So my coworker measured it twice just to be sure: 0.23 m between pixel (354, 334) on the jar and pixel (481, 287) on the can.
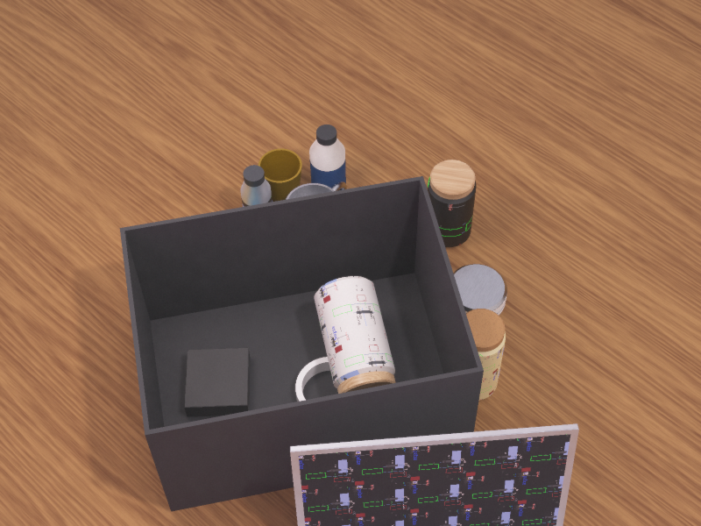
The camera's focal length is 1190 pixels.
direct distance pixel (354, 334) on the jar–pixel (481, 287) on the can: 0.23 m
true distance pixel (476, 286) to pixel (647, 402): 0.28 m
